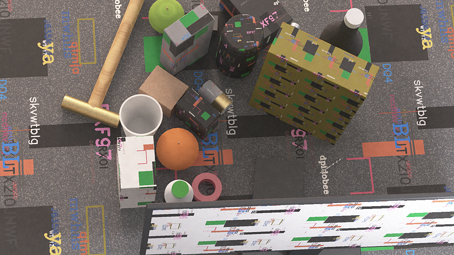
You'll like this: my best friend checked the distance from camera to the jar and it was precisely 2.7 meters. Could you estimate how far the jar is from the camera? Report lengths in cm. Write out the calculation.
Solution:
Depth ≈ 270.0 cm (given)
So the depth is 270.0 cm.
